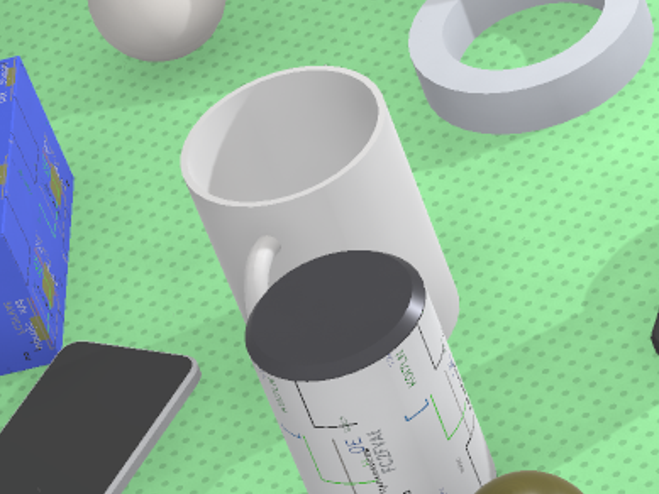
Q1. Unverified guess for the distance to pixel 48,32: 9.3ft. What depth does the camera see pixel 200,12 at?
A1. 6.6ft

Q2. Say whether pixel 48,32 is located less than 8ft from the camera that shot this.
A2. Yes

